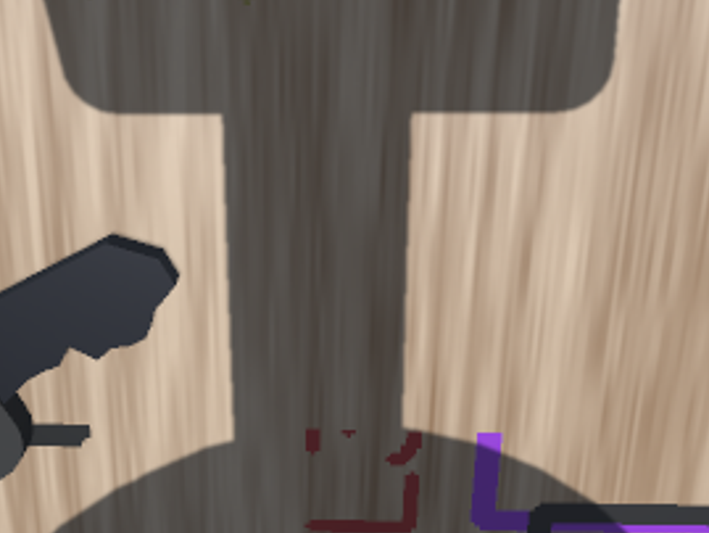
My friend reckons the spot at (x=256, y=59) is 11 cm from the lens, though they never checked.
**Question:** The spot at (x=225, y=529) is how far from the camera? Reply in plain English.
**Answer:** It's about 10.5 cm away.

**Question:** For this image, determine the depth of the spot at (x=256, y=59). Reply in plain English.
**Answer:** Its depth is about 9 cm.

